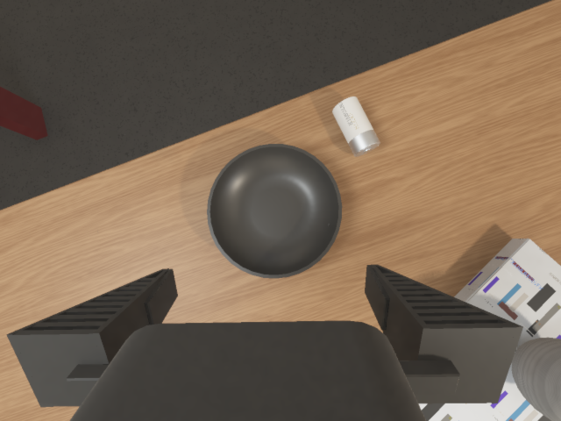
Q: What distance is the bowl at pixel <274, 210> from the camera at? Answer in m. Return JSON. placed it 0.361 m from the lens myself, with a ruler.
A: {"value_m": 0.361}
